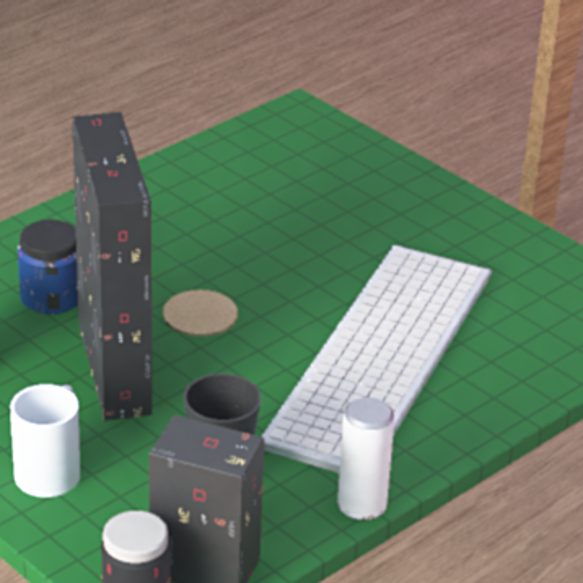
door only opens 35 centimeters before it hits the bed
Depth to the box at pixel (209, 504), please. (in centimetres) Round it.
202
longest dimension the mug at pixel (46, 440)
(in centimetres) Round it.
12
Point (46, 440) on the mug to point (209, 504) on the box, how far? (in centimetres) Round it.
23
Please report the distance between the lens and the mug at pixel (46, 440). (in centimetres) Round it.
217
